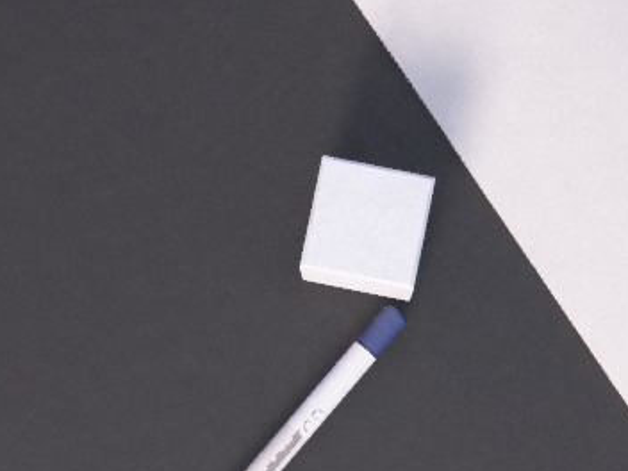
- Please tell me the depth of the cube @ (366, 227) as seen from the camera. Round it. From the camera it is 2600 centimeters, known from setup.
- Roughly 38 centimeters. The 2600 centimeters figure must have the wrong number or unit.
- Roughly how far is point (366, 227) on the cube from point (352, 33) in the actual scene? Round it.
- roughly 6 centimeters
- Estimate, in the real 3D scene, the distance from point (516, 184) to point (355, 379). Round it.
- roughly 7 centimeters
